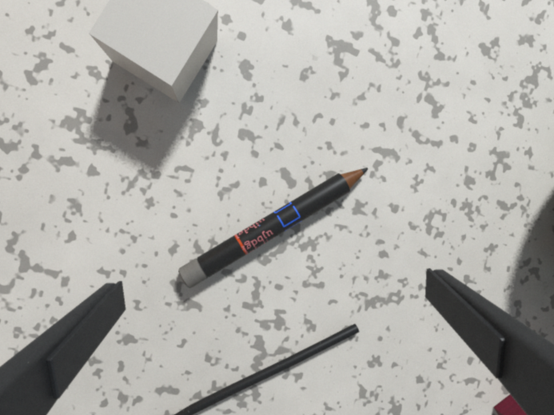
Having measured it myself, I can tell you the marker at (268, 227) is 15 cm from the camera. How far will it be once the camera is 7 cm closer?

8 cm.

